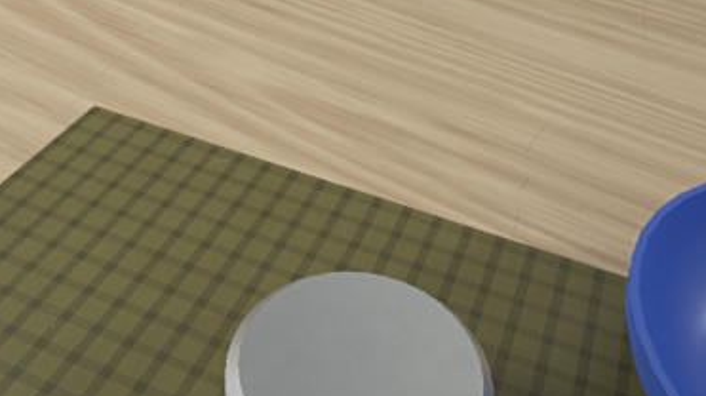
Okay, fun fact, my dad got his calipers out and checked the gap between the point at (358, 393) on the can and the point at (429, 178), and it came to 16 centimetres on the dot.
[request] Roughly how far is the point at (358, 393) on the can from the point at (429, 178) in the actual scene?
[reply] 16 centimetres
